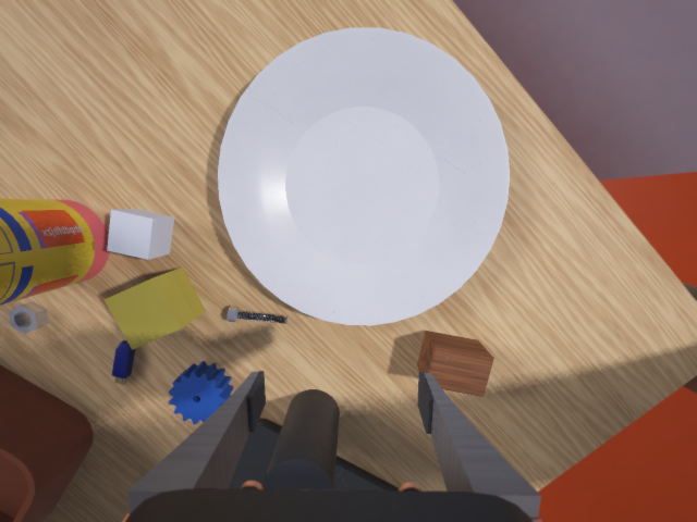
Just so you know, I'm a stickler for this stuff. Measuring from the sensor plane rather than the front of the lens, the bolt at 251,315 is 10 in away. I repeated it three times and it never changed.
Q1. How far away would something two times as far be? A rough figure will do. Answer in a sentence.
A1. That comes to 20 in.

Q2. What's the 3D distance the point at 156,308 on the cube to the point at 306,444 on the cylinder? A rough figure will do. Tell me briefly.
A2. 5 in

